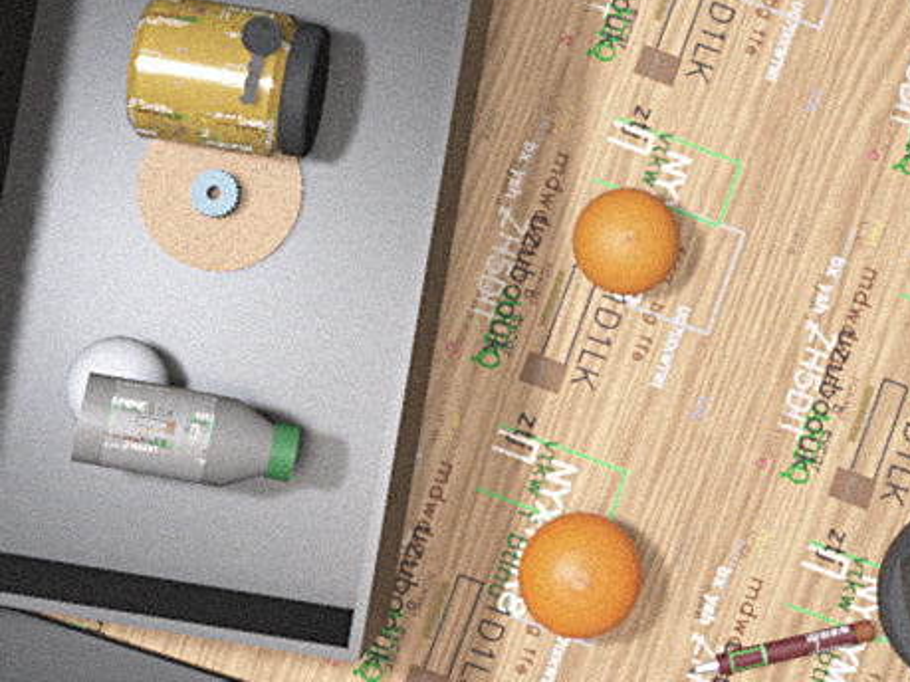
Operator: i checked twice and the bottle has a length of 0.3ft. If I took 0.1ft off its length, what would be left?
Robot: 0.2ft
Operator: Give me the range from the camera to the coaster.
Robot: 3.5ft
